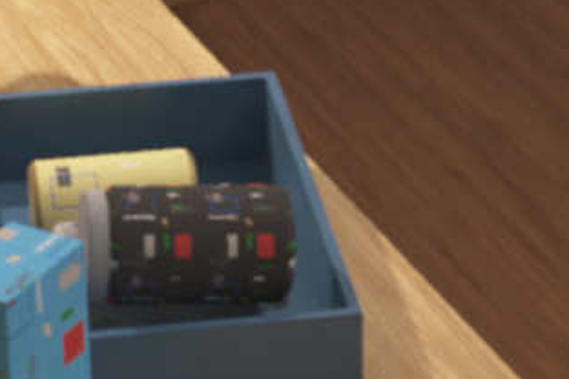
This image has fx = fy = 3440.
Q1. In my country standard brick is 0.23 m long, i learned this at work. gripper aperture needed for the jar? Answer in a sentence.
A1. The true width of the jar is 0.08 m.

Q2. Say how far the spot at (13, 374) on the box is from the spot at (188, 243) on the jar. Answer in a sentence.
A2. The direct distance between the spot at (13, 374) on the box and the spot at (188, 243) on the jar works out to 0.21 m.

